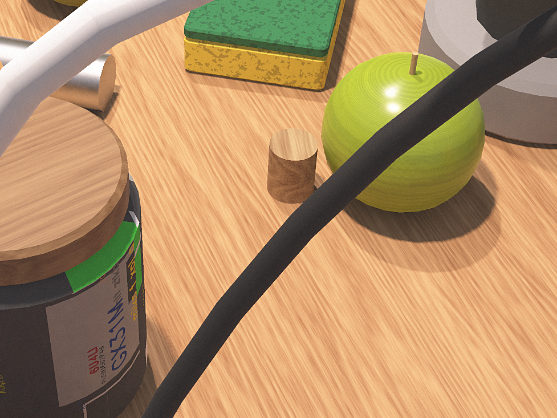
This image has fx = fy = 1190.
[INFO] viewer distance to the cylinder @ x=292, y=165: 0.5 meters
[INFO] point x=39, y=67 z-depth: 0.22 meters
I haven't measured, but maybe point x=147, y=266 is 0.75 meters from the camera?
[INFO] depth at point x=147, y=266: 0.49 meters
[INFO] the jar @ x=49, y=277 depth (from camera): 0.37 meters
